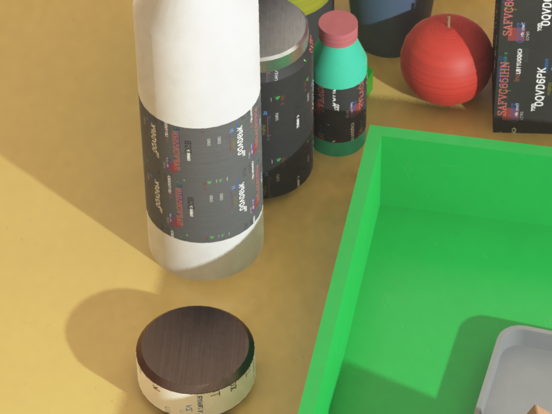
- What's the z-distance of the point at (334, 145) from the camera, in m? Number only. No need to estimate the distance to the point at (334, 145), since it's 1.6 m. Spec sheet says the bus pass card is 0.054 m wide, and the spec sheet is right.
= 1.6
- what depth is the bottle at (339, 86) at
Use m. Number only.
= 1.56
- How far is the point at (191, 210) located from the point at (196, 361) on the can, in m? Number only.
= 0.1
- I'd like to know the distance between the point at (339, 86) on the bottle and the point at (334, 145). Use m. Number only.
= 0.05
